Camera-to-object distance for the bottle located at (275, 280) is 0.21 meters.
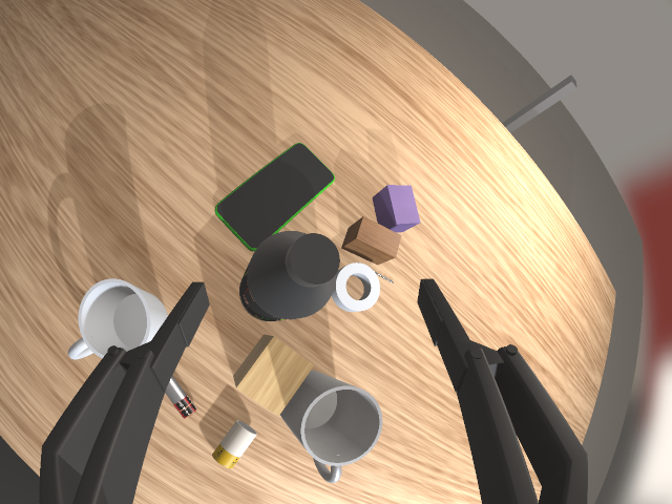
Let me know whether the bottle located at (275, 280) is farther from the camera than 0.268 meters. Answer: No.
